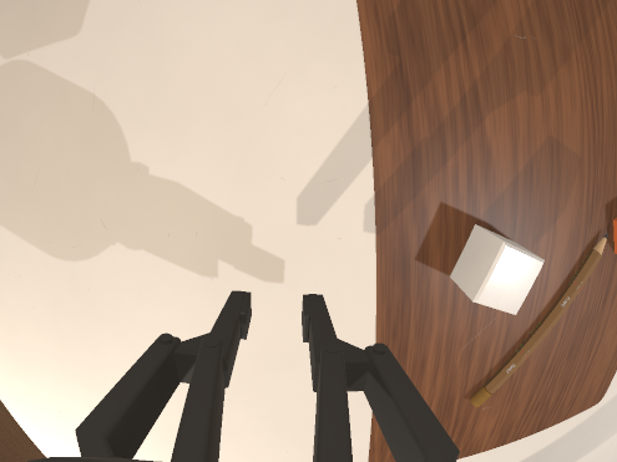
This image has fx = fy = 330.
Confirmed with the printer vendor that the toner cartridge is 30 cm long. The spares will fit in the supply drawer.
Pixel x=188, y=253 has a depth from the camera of 16 cm.
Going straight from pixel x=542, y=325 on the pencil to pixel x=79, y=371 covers 32 cm.
